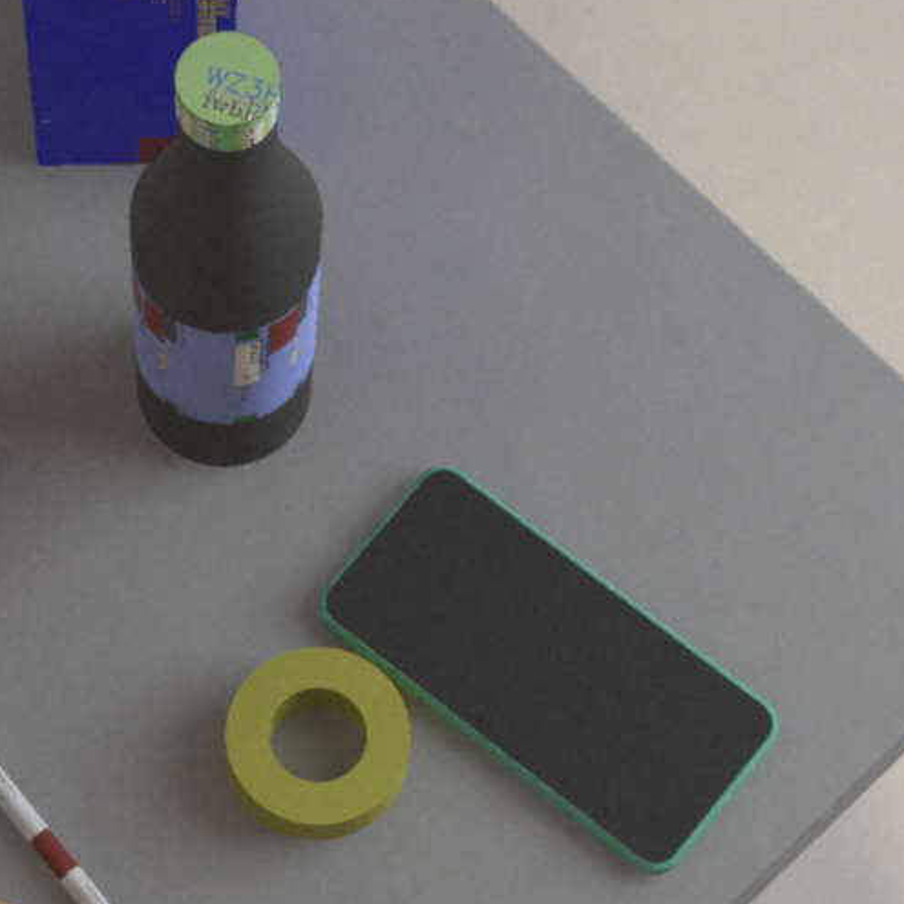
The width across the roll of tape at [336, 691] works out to 0.06 m.
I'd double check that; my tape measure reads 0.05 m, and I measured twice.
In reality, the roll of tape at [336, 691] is 0.05 m wide.
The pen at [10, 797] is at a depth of 1.04 m.
